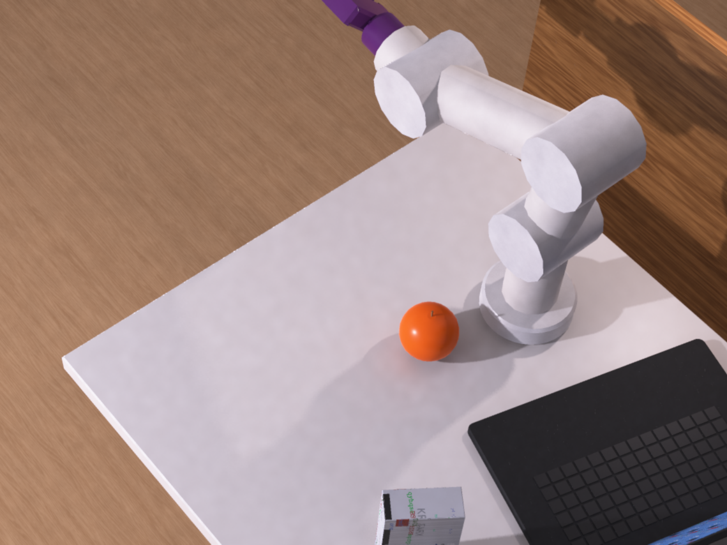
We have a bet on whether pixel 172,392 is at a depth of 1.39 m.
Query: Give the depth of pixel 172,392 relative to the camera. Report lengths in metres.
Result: 1.85 meters.
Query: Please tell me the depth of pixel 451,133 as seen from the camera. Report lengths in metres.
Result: 2.13 meters.
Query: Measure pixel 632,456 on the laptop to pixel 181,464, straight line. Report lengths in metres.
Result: 0.56 meters.
